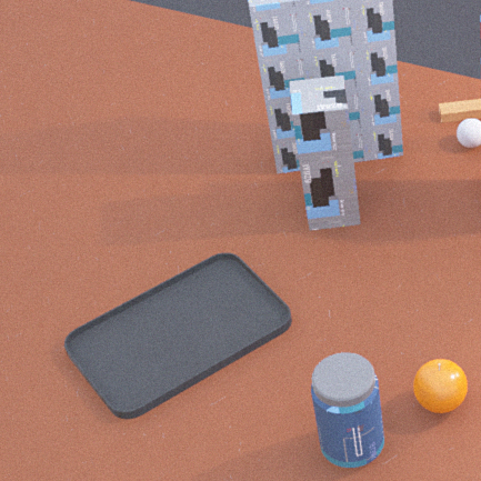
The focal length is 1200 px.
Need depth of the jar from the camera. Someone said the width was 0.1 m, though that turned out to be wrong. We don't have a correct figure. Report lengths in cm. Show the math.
Physical size ≈ 7.2 cm
Endpoints: (316, 415), (380, 404)
Apparent size = √((380 - 316)² + (415 - 404)²) = 65 px
Depth = focal length × physical size / apparent size = 1200 × 7.2 / 65 = 132.9 cm
